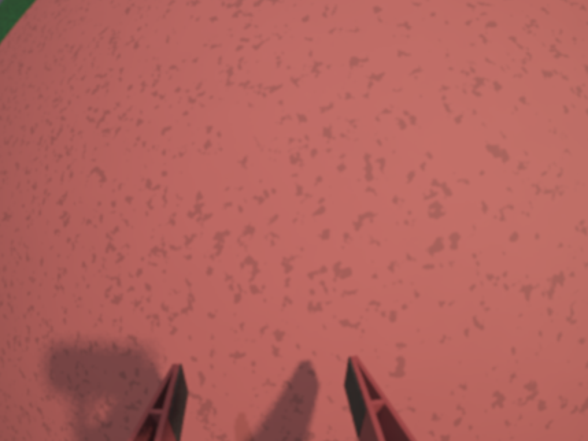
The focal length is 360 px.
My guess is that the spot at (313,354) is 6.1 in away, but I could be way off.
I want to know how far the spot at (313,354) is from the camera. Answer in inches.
6.5 in
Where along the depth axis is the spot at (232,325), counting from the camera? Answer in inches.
7 in
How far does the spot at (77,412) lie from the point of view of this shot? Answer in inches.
8 in
